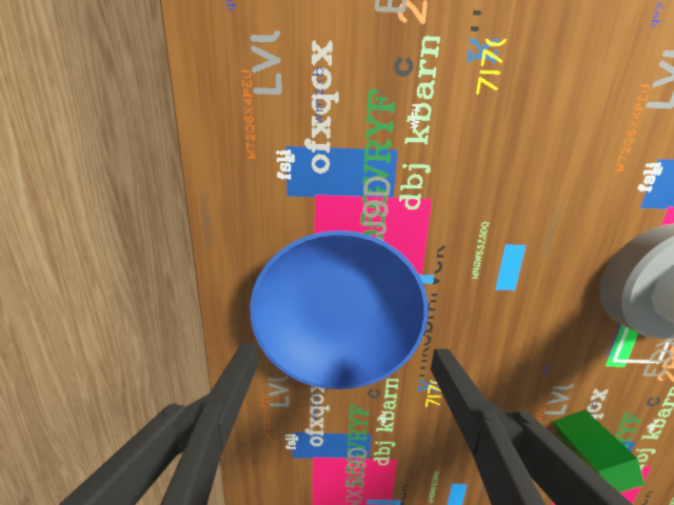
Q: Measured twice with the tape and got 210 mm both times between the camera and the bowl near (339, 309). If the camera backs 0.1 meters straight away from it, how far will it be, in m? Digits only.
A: 0.31
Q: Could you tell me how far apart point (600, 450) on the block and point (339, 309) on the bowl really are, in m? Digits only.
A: 0.248
